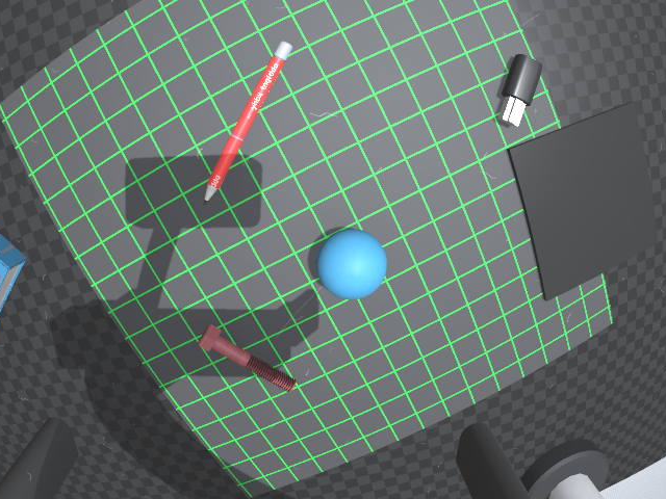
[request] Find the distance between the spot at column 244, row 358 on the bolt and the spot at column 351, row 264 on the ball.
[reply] Straight-line distance, the spot at column 244, row 358 on the bolt to the spot at column 351, row 264 on the ball: 3.8 inches.
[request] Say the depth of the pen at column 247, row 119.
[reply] The pen at column 247, row 119 is at a depth of 9.5 inches.
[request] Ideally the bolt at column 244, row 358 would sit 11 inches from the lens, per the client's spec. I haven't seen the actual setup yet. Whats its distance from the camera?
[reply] The bolt at column 244, row 358 sits 10.8 inches from the camera.
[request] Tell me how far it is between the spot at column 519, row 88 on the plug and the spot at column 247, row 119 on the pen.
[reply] The direct distance between the spot at column 519, row 88 on the plug and the spot at column 247, row 119 on the pen works out to 6.2 inches.
